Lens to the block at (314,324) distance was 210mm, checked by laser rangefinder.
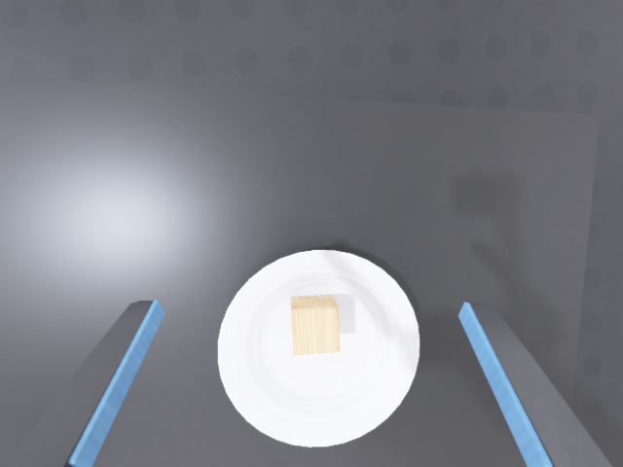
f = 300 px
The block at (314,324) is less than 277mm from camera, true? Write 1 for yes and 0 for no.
1
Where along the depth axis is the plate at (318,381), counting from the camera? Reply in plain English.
248mm from the camera.
